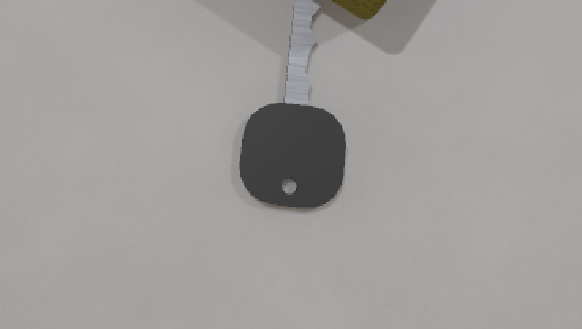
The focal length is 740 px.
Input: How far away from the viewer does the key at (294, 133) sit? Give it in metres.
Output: 0.192m
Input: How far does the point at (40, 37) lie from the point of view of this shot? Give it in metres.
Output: 0.191m
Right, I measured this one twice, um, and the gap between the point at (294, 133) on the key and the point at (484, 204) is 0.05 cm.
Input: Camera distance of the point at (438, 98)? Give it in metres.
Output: 0.199m
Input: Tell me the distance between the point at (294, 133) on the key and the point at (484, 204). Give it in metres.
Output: It looks closer to 0.05m, so I'd double-check that 0.05 cm.
